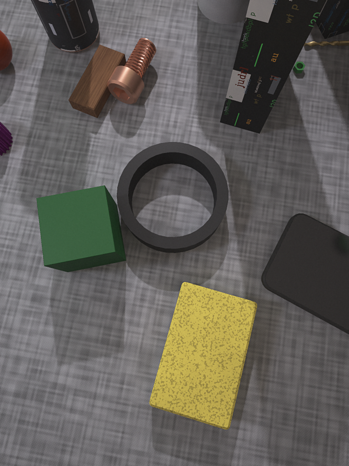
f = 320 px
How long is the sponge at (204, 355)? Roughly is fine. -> The longest visible dimension of the sponge at (204, 355) is 4 inches.
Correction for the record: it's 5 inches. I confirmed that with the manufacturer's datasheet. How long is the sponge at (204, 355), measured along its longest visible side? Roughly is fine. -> Along its longest axis, the sponge at (204, 355) measures 5 inches.
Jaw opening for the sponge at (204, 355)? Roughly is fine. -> The physical width of the sponge at (204, 355) comes out to 3 inches.
